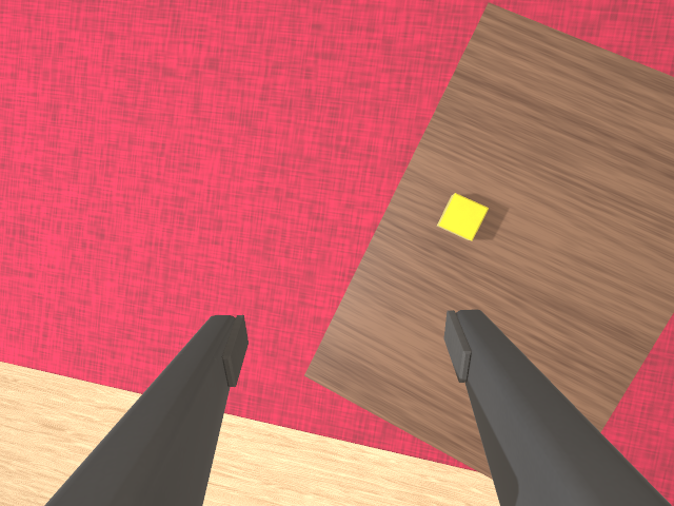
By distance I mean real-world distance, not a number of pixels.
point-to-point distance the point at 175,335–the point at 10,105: 34cm
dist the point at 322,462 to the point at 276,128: 116.7cm
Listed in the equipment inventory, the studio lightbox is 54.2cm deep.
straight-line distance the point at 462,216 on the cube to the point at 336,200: 13.1cm
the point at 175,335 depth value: 48.1cm
